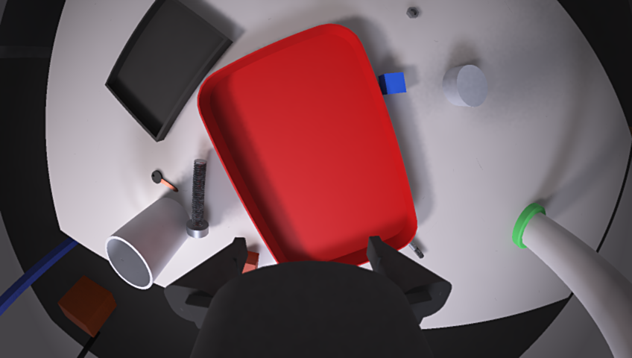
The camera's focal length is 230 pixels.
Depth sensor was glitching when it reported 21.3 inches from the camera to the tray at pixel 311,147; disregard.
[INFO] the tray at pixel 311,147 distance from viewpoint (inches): 9.9
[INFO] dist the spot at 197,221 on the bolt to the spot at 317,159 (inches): 6.6
